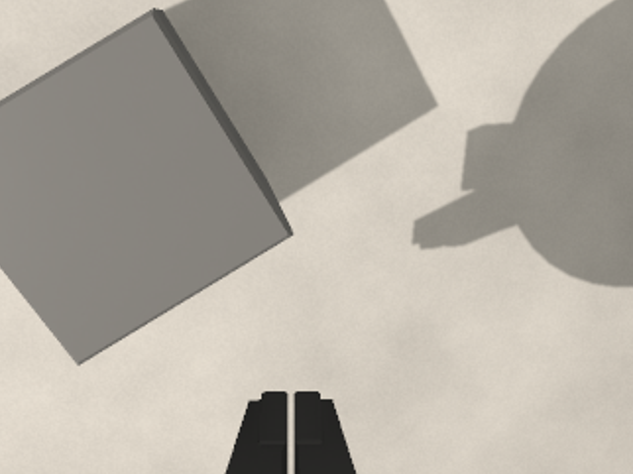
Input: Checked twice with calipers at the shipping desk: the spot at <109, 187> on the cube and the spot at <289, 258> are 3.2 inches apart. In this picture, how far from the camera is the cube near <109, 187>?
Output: 5.5 inches
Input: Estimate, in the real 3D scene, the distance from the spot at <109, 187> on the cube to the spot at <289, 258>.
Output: 3.2 inches
